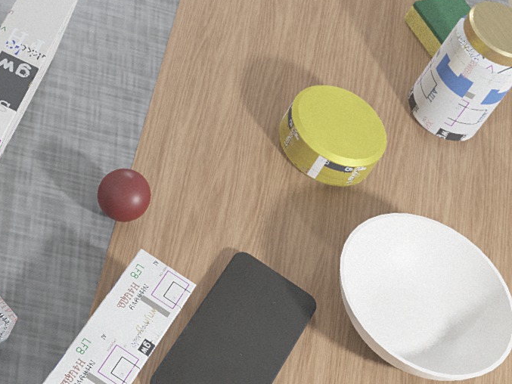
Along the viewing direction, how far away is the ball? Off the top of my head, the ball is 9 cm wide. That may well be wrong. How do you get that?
True span: about 3.9 cm
Endpoints: (105, 214), (143, 176)
Apparent span = sqrt((143 - 105)^2 + (214 - 176)^2) = 54 px
Focal length: about 1490 px
Depth = focal length * true span / apparent span = 1490 * 3.9 / 54 = 107.6 cm
